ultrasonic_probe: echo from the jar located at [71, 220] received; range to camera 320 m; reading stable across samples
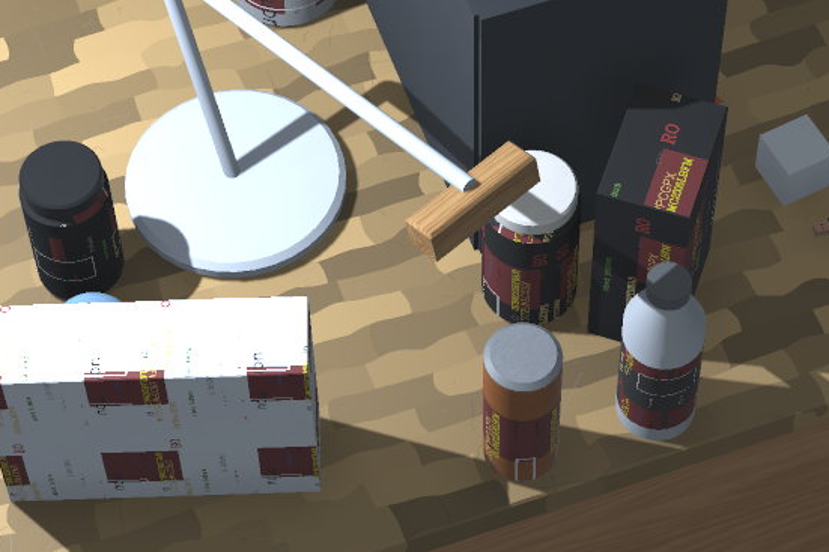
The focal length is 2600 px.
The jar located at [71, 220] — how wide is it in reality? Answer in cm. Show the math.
320 m can't be right, so I'll go by the picture.
Distance from the camera ≈ 185.4 cm
Opposite edges: (27, 227), (114, 209)
Size in pixels = sqrt((114 - 27)^2 + (227 - 209)^2) = 89 px
True size = distance from the camera * size in pixels / focal length = 185.4 * 89 / 2600 = 6.3 cm
